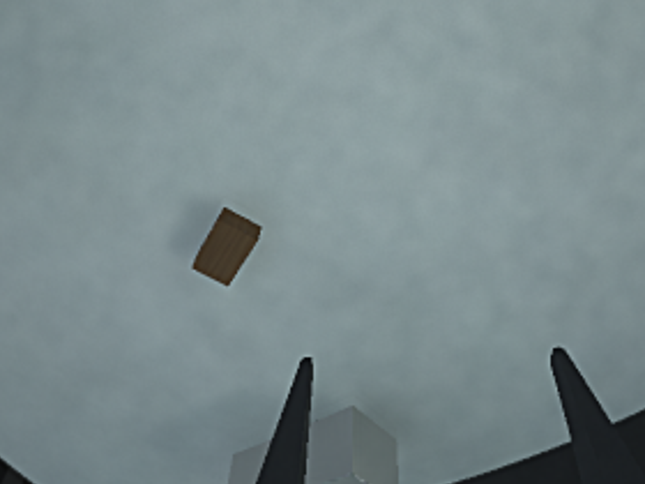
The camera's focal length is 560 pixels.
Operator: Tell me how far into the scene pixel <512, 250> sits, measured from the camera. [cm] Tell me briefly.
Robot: 22.8 centimetres.
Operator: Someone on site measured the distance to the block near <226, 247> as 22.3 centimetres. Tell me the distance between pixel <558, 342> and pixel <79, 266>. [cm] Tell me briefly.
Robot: Straight line: 23.2 centimetres.
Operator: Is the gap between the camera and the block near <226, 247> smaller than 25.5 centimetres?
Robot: yep
